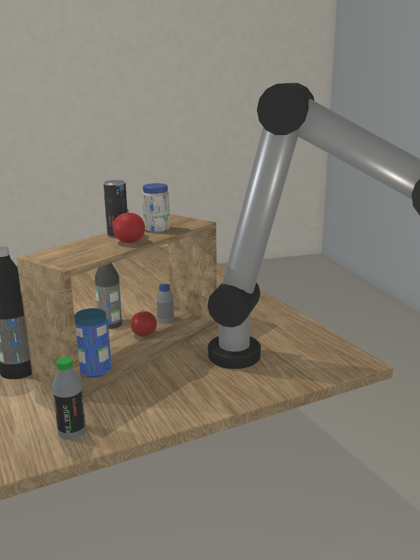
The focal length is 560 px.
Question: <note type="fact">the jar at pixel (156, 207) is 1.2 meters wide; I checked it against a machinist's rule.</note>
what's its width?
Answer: About 0.07 meters, going by the photo. Is 1.2 meters a typo?

